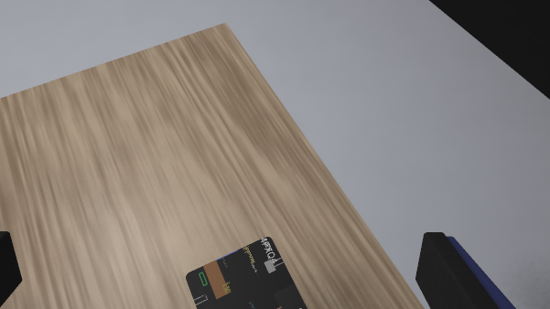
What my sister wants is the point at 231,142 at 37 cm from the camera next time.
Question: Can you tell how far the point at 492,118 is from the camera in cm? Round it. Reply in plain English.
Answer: It's 29 cm away.

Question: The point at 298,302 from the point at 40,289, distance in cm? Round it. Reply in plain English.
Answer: Roughly 14 cm.

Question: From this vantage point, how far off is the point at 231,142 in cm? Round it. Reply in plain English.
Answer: Roughly 28 cm.

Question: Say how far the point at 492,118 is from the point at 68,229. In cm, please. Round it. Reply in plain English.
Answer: Estimated: 30 cm.

